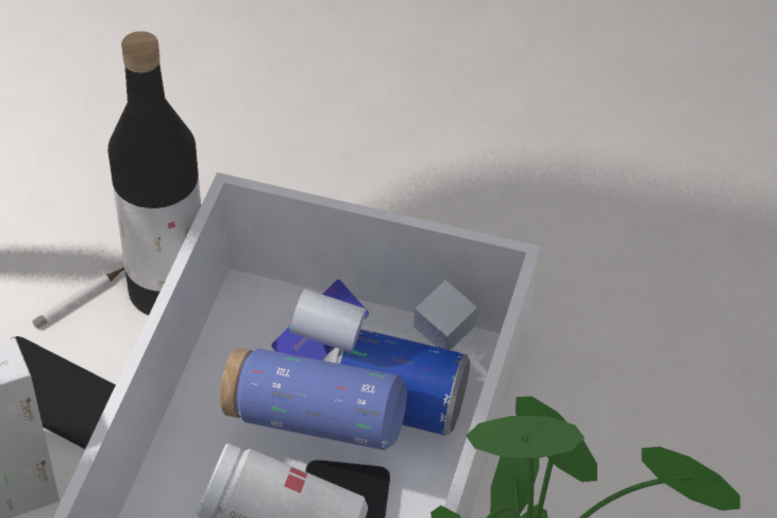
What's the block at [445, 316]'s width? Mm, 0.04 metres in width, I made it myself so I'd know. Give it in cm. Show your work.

Real span = 4.0 cm (as stated)
There's nothing to calculate: the width is 4.0 cm.
